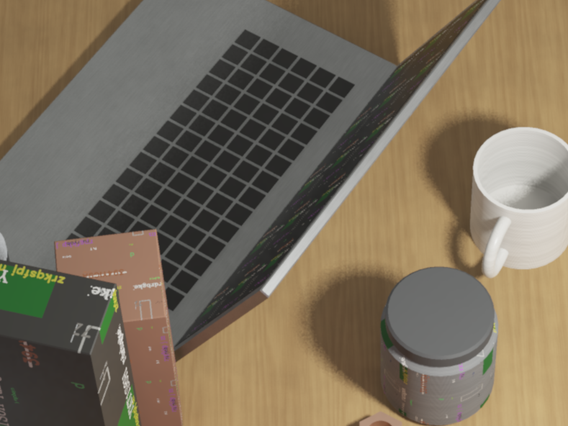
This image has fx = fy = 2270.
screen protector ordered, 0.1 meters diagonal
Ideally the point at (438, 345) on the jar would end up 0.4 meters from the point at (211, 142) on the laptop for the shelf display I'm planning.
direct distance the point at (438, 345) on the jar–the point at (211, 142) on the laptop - 0.3 meters
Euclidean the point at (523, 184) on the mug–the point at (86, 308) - 0.5 meters
